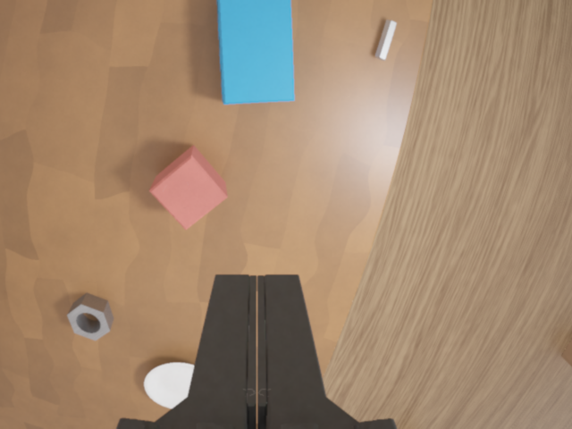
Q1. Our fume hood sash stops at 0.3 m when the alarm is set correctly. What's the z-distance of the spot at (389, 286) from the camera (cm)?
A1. 129.2 centimeters

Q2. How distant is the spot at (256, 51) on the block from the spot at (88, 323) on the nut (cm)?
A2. 29.2 centimeters

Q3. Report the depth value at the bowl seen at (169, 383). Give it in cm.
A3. 36.8 centimeters

